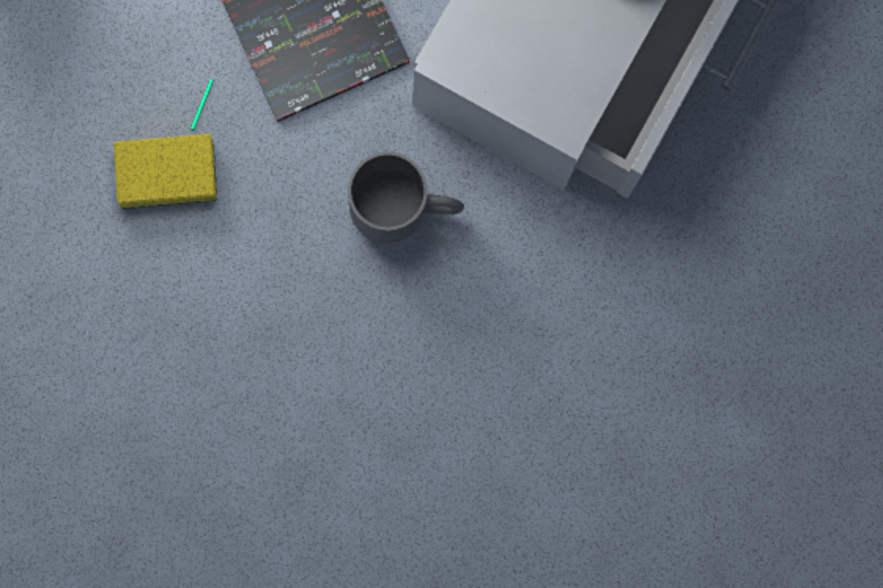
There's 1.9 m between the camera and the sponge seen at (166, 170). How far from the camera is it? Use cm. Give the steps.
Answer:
Distance from the camera = 190.0 cm (as stated)
Answer: 190.0 cm
